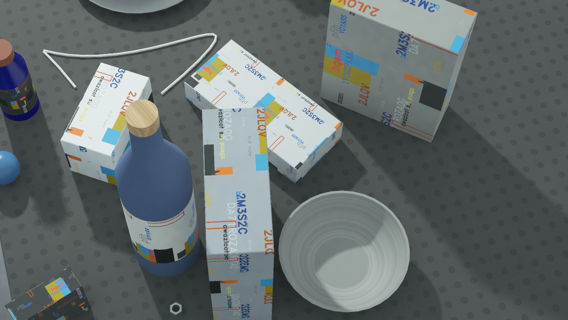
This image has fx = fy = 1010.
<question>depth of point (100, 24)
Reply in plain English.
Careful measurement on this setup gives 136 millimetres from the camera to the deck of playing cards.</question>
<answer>Around 1328 millimetres.</answer>
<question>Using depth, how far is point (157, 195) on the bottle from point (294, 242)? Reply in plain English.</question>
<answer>Roughly 229 millimetres.</answer>
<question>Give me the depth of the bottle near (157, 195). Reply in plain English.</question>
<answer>I'd say 992 millimetres.</answer>
